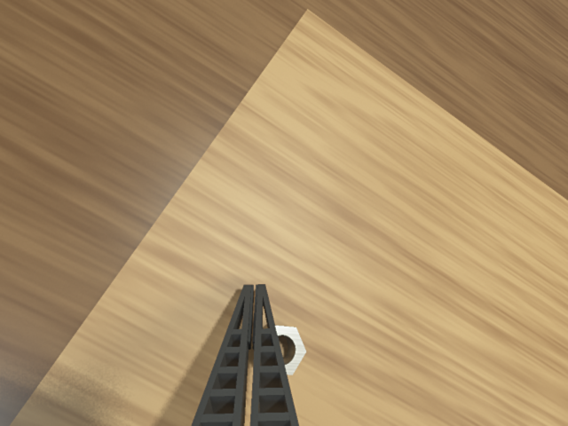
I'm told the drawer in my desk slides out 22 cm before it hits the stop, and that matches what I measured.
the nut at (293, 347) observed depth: 15.7 cm.
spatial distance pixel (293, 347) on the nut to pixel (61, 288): 9.8 cm.
